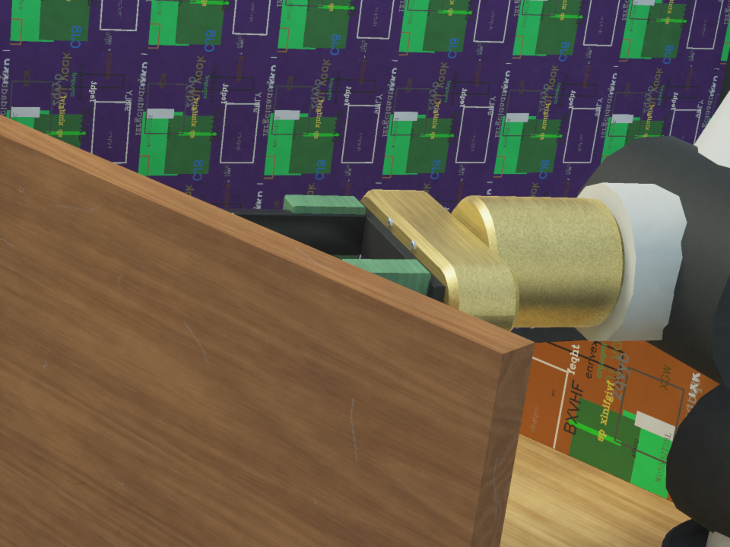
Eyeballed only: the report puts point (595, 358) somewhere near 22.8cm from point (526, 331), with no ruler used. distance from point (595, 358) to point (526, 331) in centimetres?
16.5 cm.
